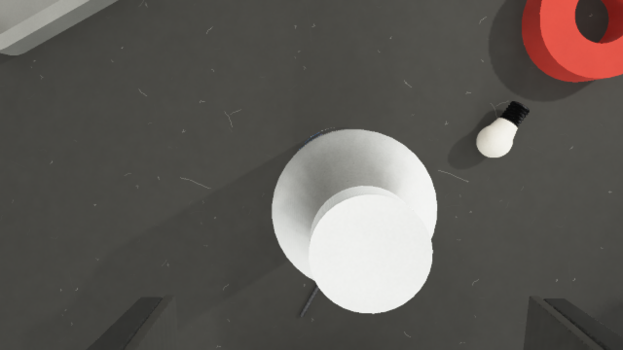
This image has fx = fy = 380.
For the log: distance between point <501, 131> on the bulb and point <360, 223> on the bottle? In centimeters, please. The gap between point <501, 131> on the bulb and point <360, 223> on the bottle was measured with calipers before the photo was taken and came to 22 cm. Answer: 22 cm
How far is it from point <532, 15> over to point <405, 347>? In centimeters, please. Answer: 29.6 cm
